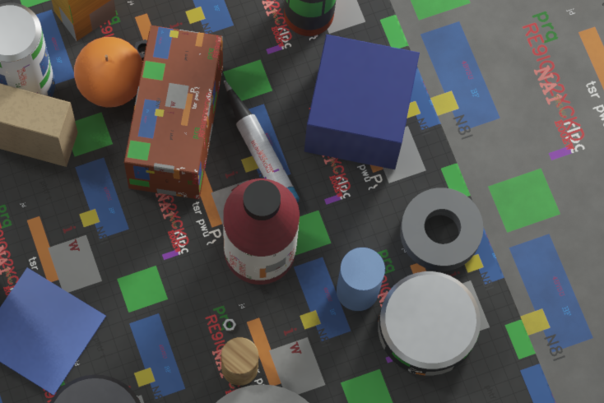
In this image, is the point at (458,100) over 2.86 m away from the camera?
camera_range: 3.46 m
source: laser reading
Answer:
Yep
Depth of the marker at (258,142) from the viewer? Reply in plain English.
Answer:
Seen from the camera, the marker at (258,142) lies at a depth of 2.23 m.
